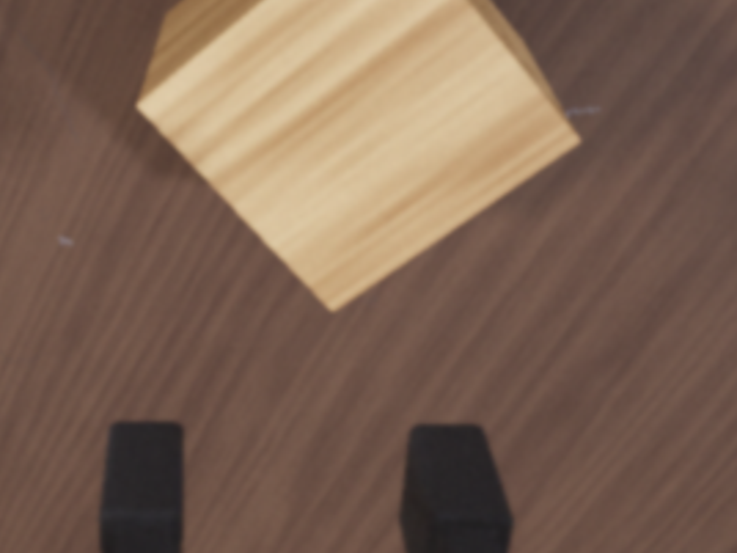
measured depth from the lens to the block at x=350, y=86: 6.8 inches.
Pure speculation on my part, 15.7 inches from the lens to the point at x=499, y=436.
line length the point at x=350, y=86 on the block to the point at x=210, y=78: 0.8 inches.
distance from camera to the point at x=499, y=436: 10.5 inches.
